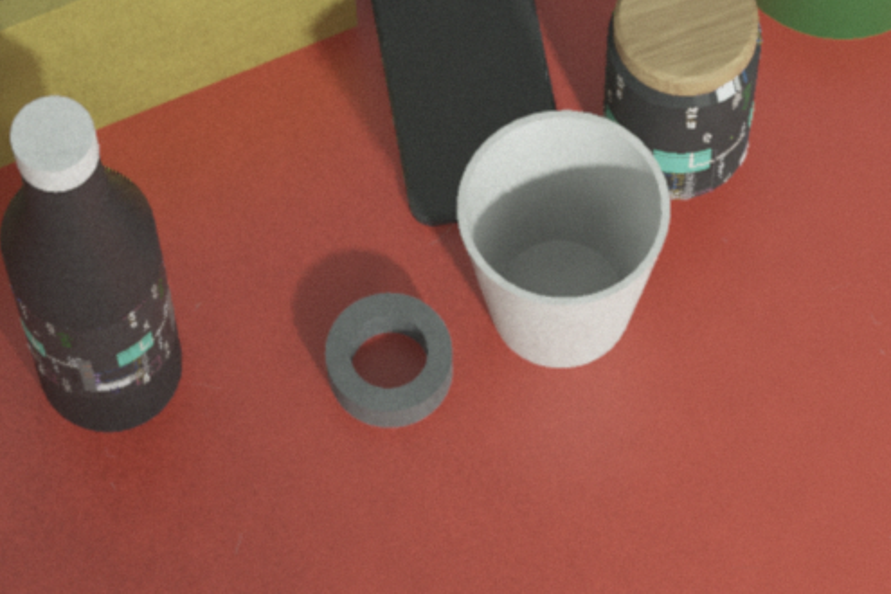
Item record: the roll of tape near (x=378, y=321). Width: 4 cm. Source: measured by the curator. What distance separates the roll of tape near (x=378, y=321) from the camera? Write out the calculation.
Actual span = 4.0 cm (as stated)
Edges: (326, 360), (452, 360)
Apparent span = 452 - 326 = 126 px
Focal length: about 3970 px
Distance from the camera = focal length * actual span / apparent span = 3970 * 4.0 / 126 = 126.0 cm
